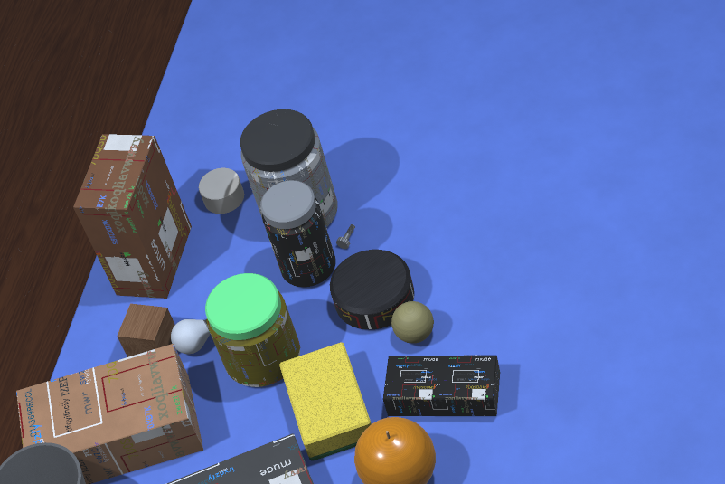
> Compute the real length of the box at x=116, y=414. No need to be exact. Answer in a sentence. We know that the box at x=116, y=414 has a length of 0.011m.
It looks closer to 0.2m, so I'd double-check that 0.011m.
